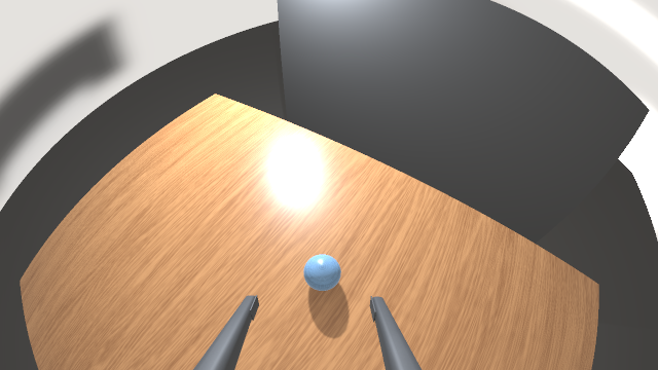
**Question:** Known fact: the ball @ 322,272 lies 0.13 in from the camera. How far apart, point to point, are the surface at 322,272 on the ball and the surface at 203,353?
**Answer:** approximately 7 in

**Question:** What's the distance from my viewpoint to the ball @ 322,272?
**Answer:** 0.13 in can't be right. It looks like about 9 in.

